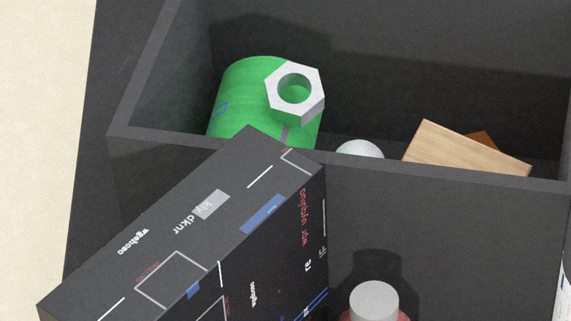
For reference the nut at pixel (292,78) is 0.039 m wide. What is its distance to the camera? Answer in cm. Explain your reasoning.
True size = 3.9 cm (as stated)
Endpoints: (267, 100), (321, 88)
Apparent size = √((321 - 267)² + (100 - 88)²) = 55 px
Focal length ≈ 1330 px
Depth = focal length × true size / apparent size = 1330 × 3.9 / 55 = 94.3 cm
